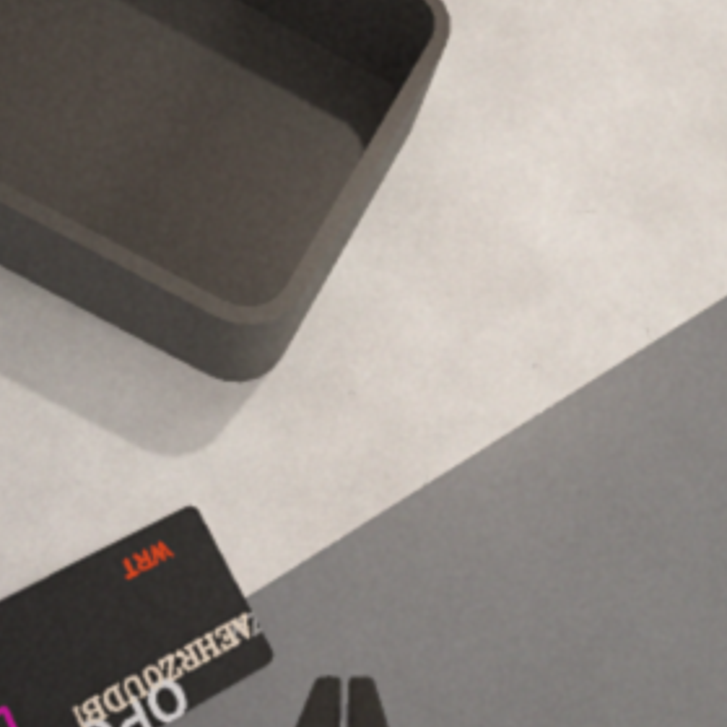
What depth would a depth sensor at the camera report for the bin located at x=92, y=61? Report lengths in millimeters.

347 millimetres from the camera.

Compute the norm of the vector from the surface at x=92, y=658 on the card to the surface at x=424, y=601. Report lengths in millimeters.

About 101 millimetres, straight-line.

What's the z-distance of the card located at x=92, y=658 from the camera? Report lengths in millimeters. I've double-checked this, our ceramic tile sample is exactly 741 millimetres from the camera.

The depth is 284 millimetres.

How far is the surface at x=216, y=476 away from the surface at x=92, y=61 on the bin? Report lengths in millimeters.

They're about 152 millimetres apart.

